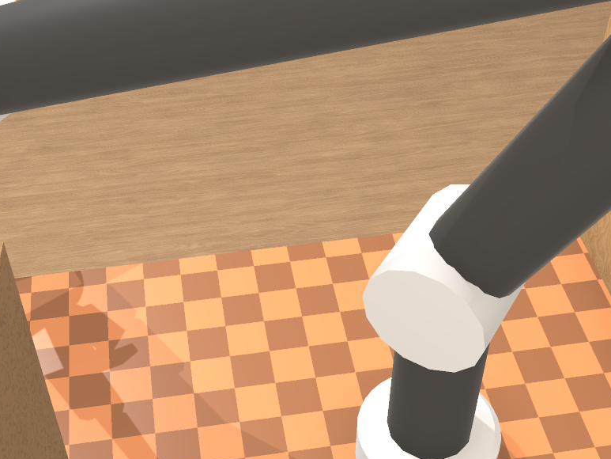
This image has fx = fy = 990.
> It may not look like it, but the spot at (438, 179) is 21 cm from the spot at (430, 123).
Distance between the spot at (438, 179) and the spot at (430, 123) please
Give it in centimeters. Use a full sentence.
The straight-line distance between the spot at (438, 179) and the spot at (430, 123) is 21 cm.
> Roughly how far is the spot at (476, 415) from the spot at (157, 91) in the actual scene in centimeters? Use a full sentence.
Going straight from the spot at (476, 415) to the spot at (157, 91) covers 197 cm.
